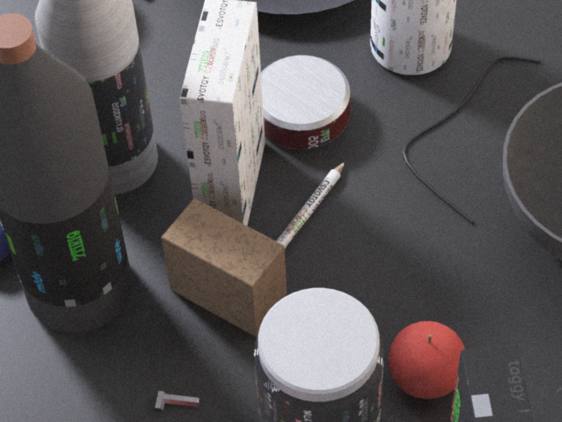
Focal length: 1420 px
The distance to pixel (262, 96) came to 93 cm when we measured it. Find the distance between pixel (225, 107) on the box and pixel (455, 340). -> 18.6 cm.
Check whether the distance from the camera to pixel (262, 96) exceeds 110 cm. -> No.
